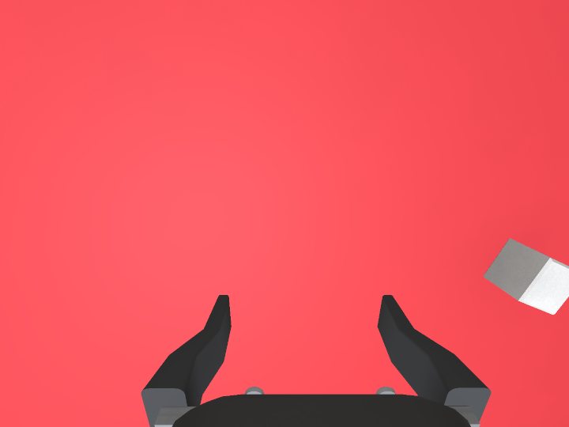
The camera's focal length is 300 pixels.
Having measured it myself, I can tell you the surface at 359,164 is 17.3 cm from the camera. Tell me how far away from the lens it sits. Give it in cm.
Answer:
17.3
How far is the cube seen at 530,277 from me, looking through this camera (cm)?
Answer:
18.1
